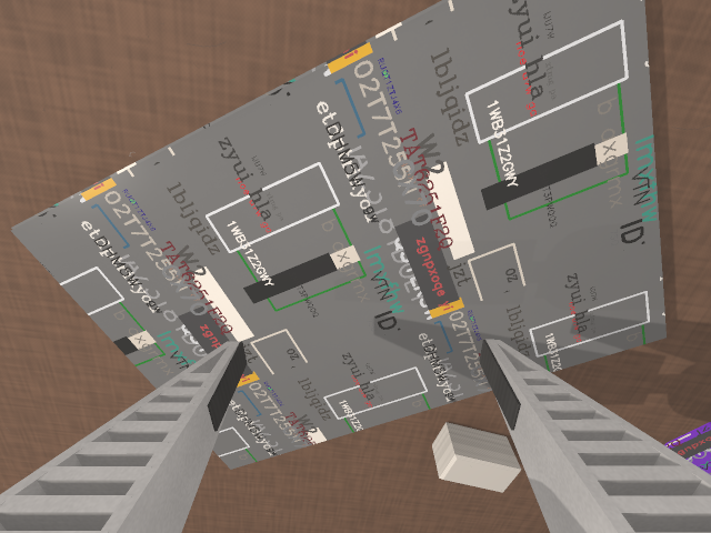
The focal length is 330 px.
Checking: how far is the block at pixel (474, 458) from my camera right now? 17.1 cm
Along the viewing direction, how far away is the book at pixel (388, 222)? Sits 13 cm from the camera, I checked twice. 13 cm
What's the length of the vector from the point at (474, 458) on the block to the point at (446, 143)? 15.4 cm
